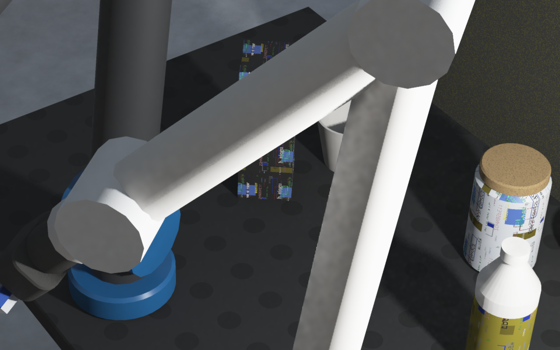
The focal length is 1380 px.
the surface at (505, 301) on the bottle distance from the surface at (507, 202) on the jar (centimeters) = 16
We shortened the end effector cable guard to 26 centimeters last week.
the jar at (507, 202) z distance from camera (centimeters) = 156
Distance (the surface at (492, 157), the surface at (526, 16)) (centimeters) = 39
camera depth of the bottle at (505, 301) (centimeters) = 143
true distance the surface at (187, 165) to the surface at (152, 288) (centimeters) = 58
